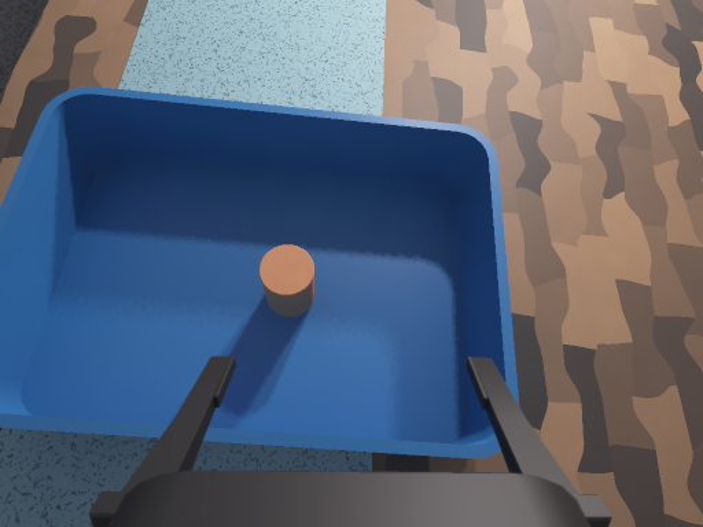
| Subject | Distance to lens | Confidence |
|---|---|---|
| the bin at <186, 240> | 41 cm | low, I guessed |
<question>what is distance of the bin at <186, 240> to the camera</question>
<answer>approximately 30.3 cm</answer>
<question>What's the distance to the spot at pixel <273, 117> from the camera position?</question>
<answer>approximately 28.2 cm</answer>
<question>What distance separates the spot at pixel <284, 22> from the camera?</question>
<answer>approximately 39.7 cm</answer>
